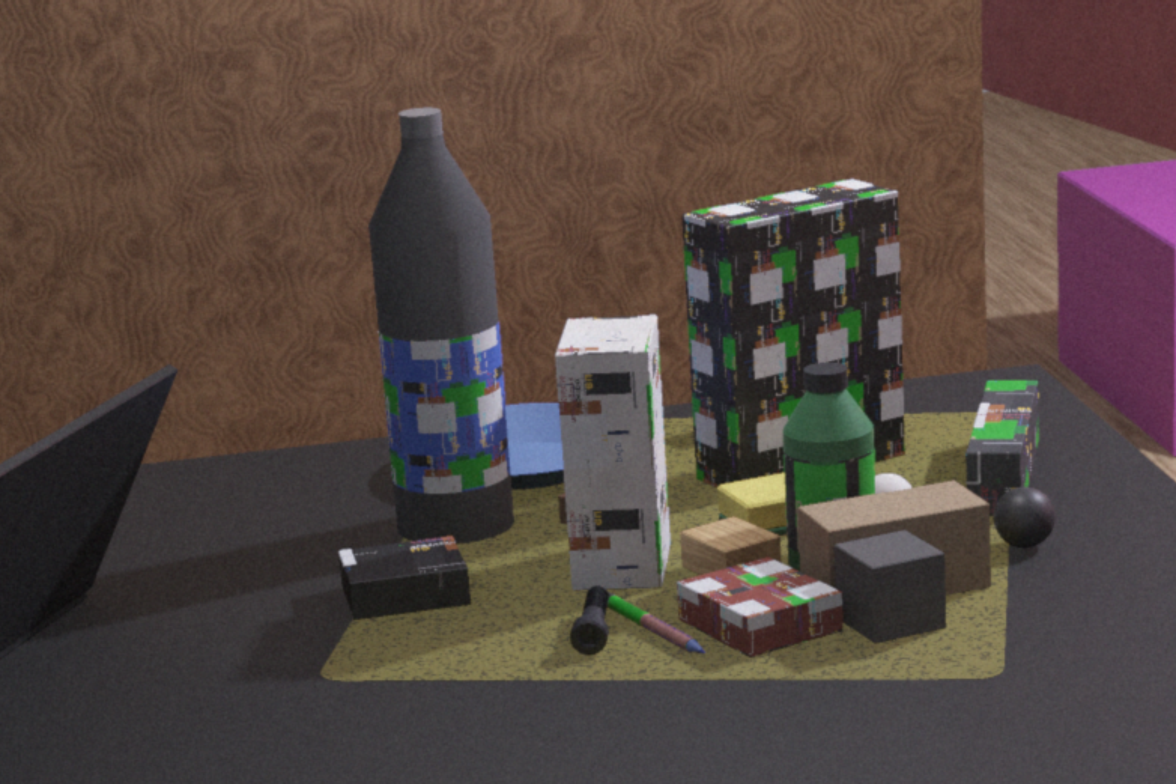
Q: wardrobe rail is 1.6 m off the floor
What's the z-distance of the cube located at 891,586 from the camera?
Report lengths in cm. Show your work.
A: Real size ≈ 6.7 cm
Endpoints: (842, 596), (944, 576)
Size in pixels = sqrt((944 - 842)^2 + (596 - 576)^2) = 104 px
Focal length ≈ 2820 px
Distance from the camera = focal length * real size / size in pixels = 2820 * 6.7 / 104 = 181.7 cm
